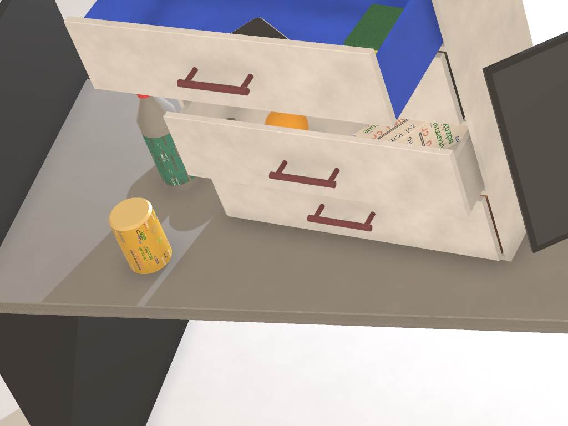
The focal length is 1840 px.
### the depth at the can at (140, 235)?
9.6ft

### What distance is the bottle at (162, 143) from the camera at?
10ft

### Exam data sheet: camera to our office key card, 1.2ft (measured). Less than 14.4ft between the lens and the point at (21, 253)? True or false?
True

